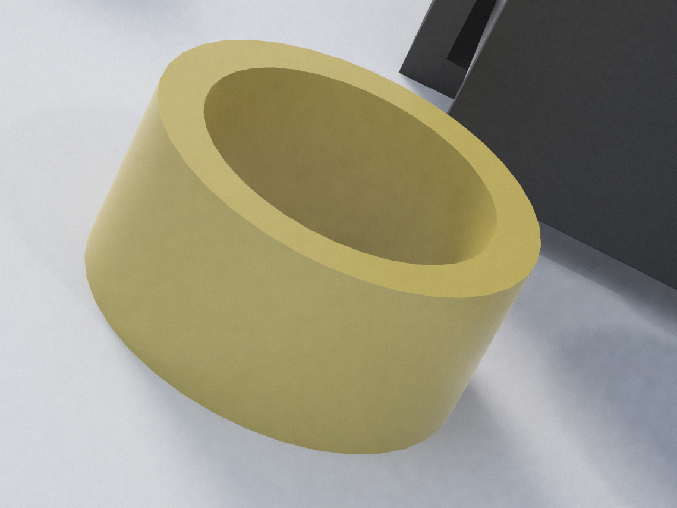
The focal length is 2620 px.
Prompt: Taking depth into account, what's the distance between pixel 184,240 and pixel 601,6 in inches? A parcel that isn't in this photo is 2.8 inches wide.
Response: 6 inches.

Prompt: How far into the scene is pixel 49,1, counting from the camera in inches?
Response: 28.5 inches.

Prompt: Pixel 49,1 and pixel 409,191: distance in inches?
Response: 5.1 inches.

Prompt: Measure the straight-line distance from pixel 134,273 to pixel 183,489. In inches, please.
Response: 2.3 inches.

